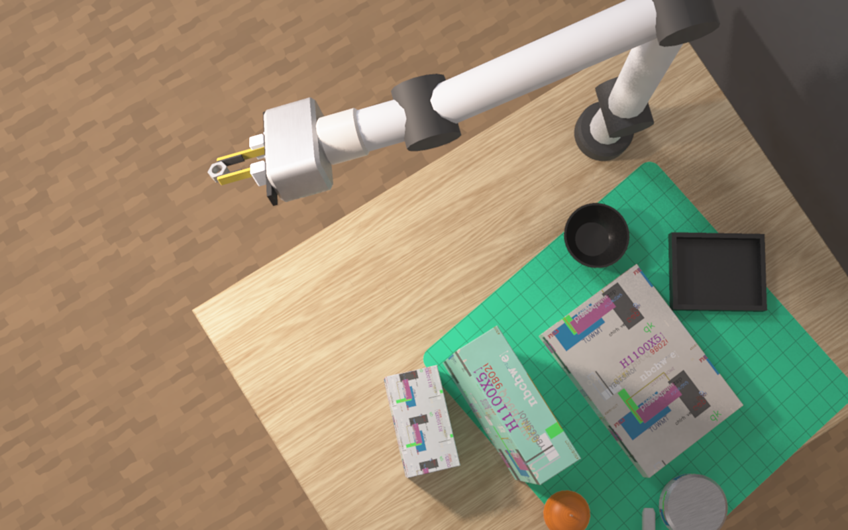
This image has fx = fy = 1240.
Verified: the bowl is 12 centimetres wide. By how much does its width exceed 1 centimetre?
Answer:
11 centimetres
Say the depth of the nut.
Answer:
185 centimetres
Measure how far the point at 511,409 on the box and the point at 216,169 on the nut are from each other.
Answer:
60 centimetres
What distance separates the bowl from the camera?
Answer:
233 centimetres
